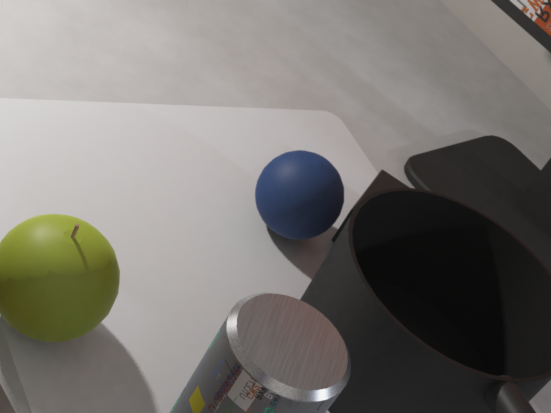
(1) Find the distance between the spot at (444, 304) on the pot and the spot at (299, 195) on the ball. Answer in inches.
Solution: 5.8 inches
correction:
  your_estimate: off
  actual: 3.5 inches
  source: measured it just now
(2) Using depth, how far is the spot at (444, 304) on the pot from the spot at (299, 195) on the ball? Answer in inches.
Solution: 3.5 inches
